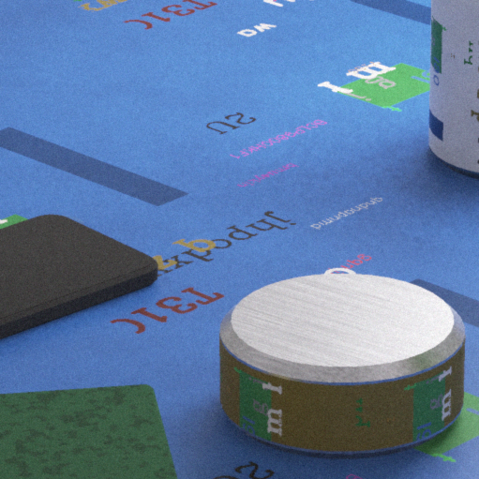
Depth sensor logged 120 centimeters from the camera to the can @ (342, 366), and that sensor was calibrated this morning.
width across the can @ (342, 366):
8.7 centimeters
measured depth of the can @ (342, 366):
120 centimeters
